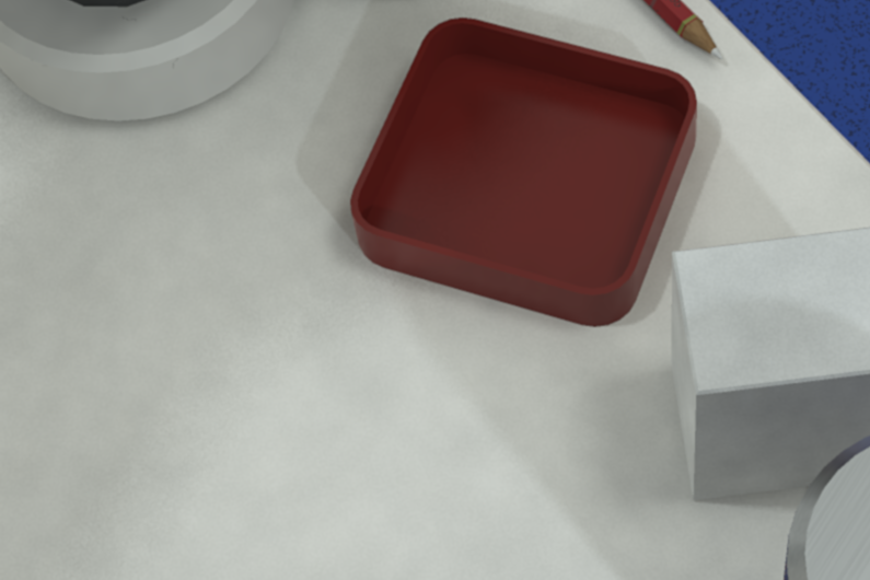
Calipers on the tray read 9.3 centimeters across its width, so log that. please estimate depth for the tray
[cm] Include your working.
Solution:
True span = 9.3 cm (given)
Edges: (382, 127), (670, 210)
Span in the image = √((670 - 382)² + (210 - 127)²) = 300 px
Focal length ≈ 2190 px
Distance from the camera = focal length · true span / span in the image = 2190 · 9.3 / 300 = 67.9 cm
